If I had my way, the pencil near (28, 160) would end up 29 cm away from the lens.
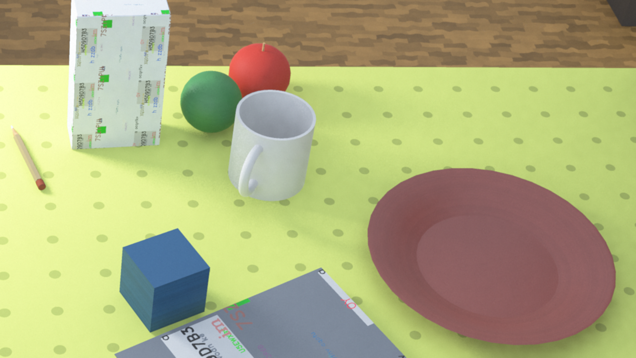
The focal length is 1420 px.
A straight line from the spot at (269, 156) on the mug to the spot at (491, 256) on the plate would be 25 cm long.
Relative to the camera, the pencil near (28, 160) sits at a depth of 145 cm.
